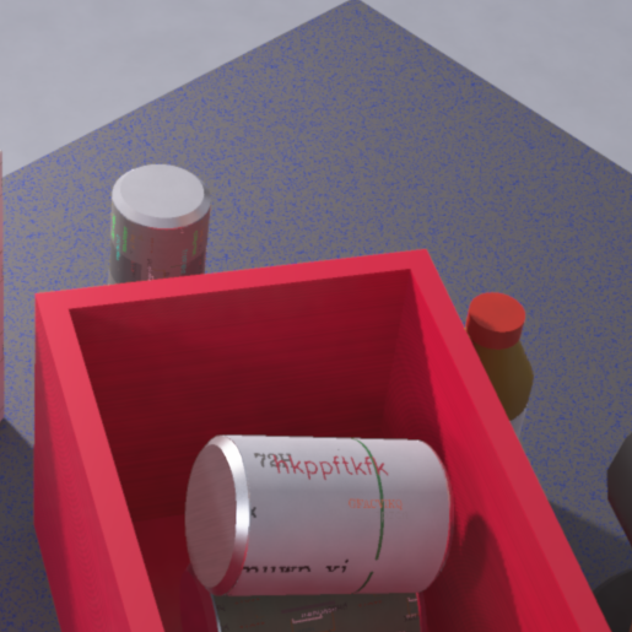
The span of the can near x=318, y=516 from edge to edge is 7.2 centimeters.
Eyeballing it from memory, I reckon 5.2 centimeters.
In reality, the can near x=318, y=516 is 7.2 centimeters wide.
